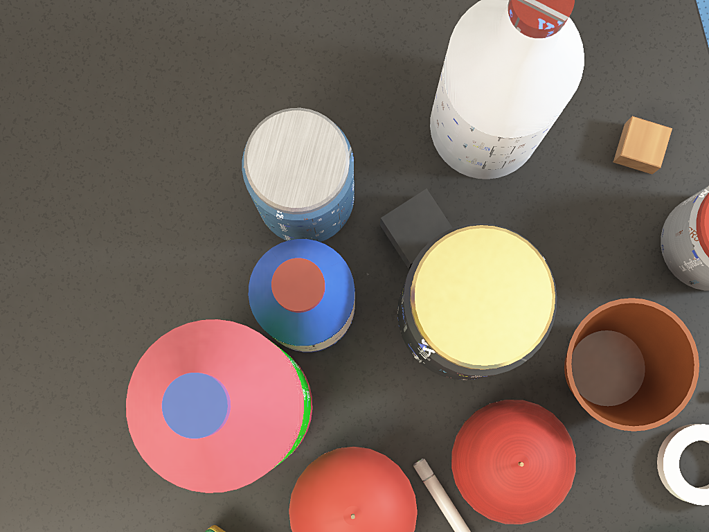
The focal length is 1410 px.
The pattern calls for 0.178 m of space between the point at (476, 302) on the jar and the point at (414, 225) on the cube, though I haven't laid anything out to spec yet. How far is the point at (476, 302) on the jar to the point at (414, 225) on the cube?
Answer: about 0.132 m
